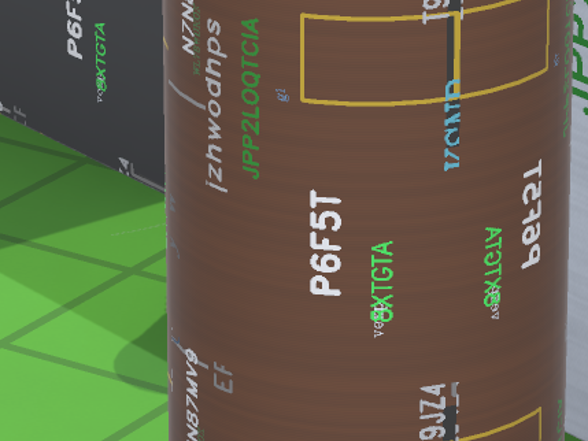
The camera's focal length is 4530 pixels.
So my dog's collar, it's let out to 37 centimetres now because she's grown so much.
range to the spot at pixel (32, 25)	89 centimetres.
